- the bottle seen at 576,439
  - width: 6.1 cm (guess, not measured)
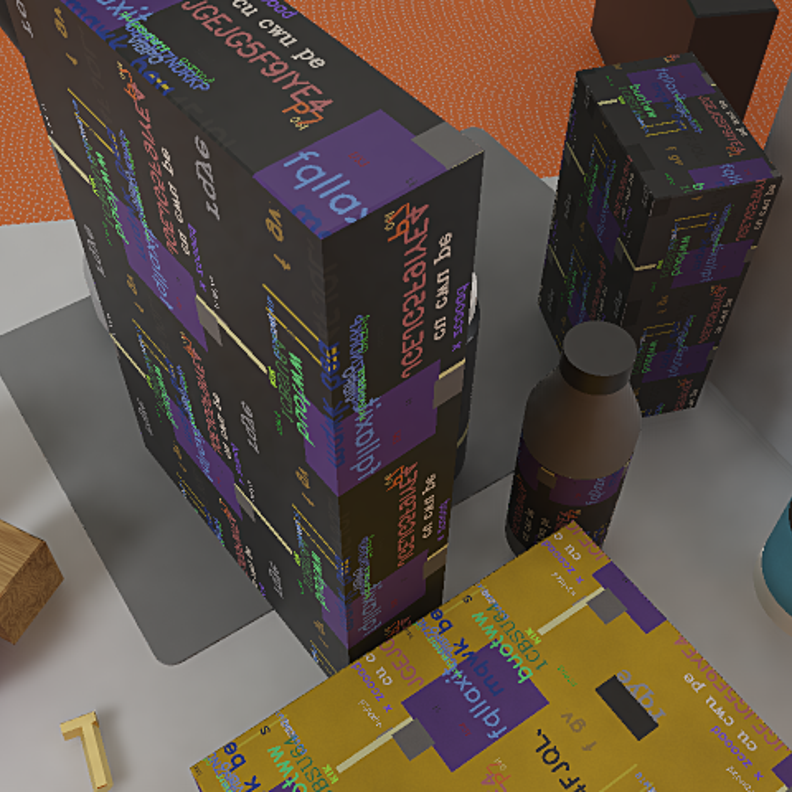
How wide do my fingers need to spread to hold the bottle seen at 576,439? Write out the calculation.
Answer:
Depth ≈ 46.6 cm
Opposite edges: (522, 431), (633, 451)
Span in pixels = √((633 - 522)² + (451 - 431)²) = 113 px
Focal length ≈ 1050 px
Physical span = depth · span in pixels / focal length = 46.6 · 113 / 1050 = 5.0 cm
